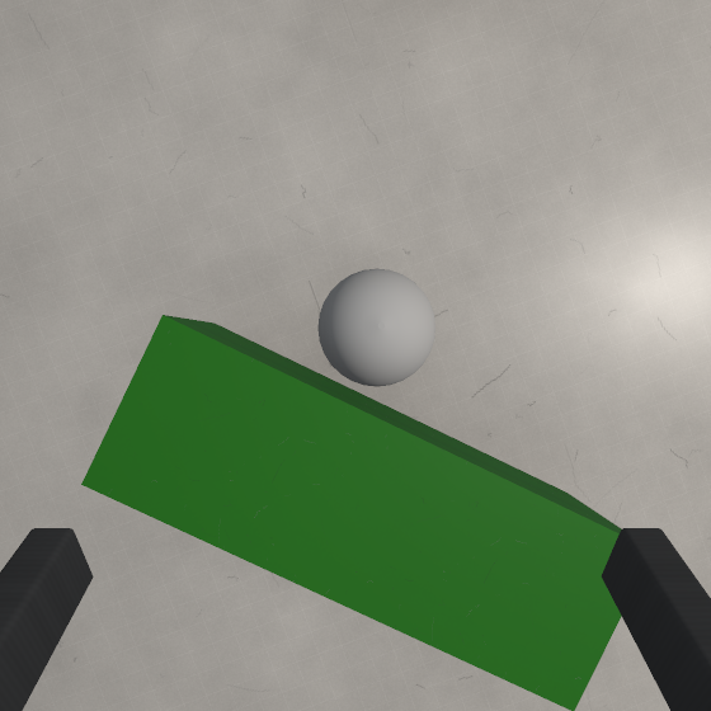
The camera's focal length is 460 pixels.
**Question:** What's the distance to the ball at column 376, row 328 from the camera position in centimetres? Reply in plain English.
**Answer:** 13.9 centimetres or so.

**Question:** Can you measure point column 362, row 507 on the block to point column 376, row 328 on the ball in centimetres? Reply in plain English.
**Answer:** Estimated: 5.1 centimetres.

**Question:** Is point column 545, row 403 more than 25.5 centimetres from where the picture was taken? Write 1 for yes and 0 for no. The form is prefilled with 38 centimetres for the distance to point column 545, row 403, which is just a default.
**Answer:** 0

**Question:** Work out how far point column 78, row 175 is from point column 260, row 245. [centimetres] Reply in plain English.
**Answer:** My estimate is 7.3 centimetres.

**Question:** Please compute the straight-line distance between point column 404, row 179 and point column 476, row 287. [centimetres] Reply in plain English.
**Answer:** Just about 5 centimetres.

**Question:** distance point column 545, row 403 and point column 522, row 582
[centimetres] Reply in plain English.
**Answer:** I'd say 7.3 centimetres.

